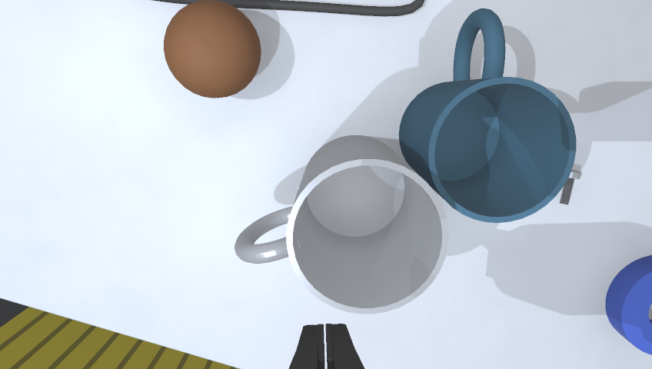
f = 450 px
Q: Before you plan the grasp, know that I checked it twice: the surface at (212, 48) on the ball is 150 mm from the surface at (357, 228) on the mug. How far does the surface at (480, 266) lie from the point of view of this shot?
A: The depth is 322 mm.
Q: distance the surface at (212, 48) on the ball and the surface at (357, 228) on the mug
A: I get 150 mm.
